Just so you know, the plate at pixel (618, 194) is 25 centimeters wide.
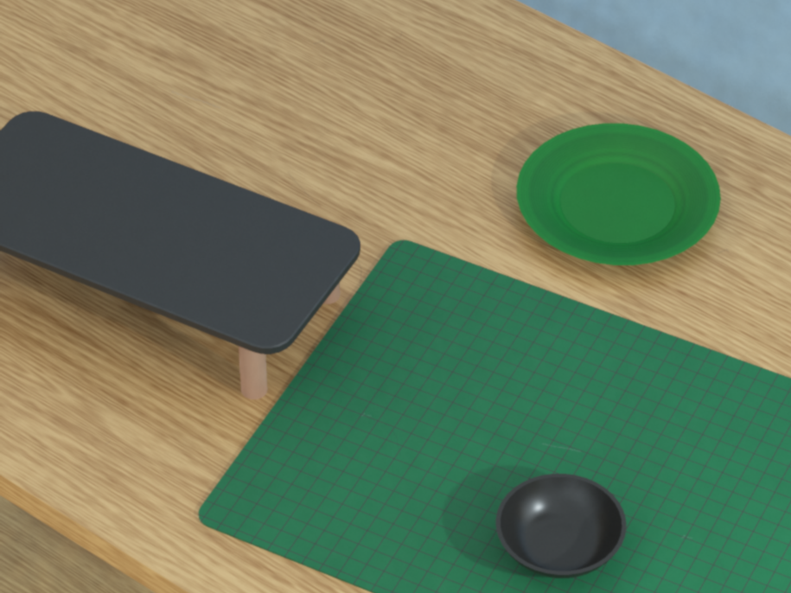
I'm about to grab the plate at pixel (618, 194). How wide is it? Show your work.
Real size: about 25.0 cm, as given
So the width is 25.0 cm.
